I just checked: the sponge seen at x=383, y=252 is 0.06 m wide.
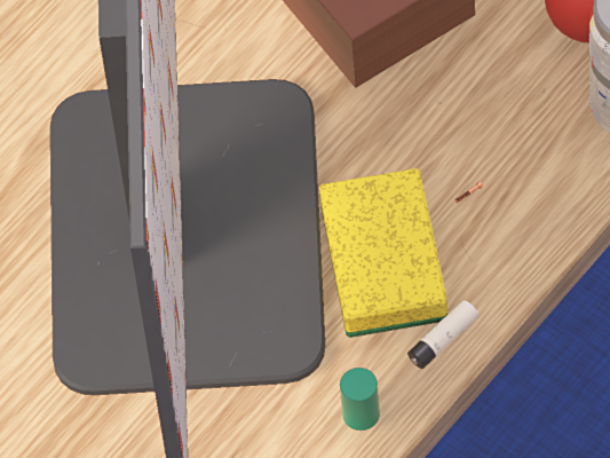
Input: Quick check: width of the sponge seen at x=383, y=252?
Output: 0.06 m
